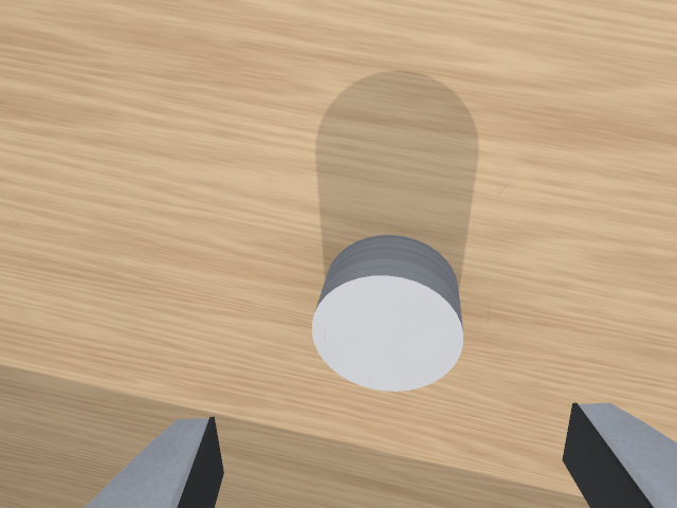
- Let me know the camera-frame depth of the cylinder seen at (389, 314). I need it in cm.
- ~14.6 centimeters.
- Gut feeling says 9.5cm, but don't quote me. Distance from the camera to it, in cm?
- ~14.6 centimeters.
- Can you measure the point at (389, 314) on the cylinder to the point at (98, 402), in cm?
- ~17.8 centimeters.
